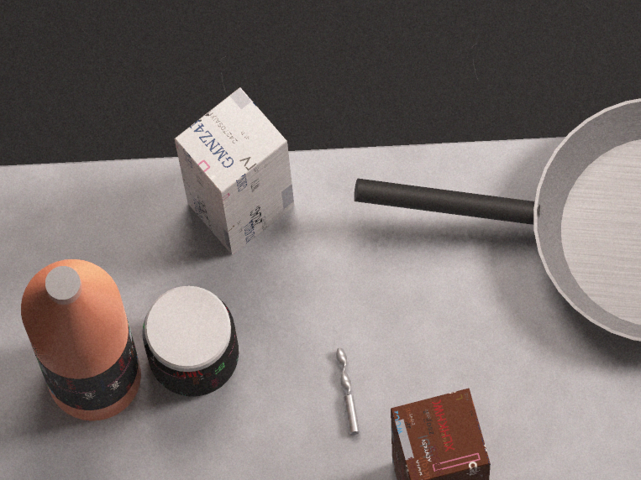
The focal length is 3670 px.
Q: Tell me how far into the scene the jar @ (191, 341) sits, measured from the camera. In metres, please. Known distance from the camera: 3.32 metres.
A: 3.32 metres
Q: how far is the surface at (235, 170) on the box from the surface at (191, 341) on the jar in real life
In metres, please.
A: About 0.17 metres
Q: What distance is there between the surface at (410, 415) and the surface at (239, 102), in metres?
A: About 0.33 metres
